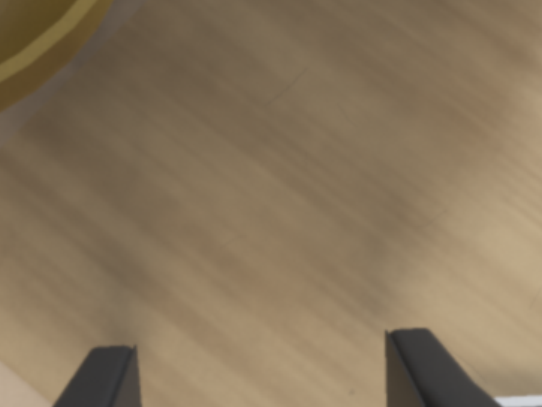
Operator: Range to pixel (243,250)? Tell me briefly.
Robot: Its depth is about 16.5 cm.
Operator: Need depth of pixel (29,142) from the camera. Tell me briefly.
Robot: Maybe 16.3 cm.
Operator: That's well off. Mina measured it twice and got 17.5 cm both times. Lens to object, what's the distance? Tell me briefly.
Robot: Depth: 17.5 cm.
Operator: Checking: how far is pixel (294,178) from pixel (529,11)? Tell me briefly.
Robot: Straight line: 10.1 cm.
